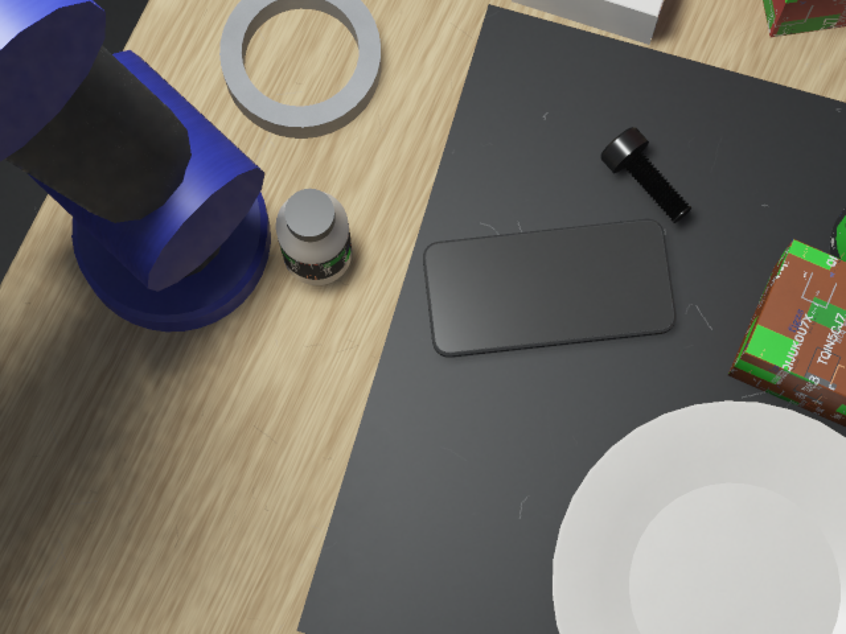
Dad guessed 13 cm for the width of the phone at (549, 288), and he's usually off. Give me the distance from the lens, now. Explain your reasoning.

Actual span ≈ 7.6 cm
Edges: (542, 230), (555, 345)
Span in the image = sqrt((555 - 542)^2 + (345 - 230)^2) = 116 px
Focal length ≈ 2060 px
Distance from the camera = focal length * actual span / span in the image = 2060 * 7.6 / 116 = 135.0 cm
